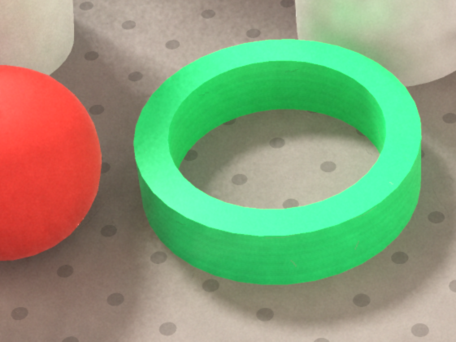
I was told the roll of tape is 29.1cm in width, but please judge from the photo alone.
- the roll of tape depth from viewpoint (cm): 51.7
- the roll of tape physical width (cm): 9.7
